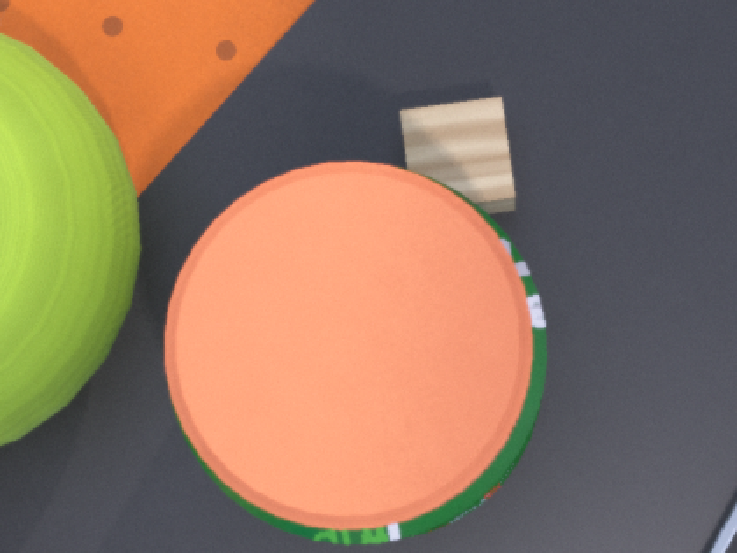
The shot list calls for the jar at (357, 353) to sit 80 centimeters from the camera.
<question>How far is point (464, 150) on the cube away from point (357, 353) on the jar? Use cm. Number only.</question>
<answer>9.2</answer>
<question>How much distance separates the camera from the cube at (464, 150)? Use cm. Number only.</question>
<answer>44.3</answer>
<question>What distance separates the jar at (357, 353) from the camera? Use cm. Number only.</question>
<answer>36</answer>
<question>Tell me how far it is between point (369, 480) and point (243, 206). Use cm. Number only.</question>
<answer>4.5</answer>
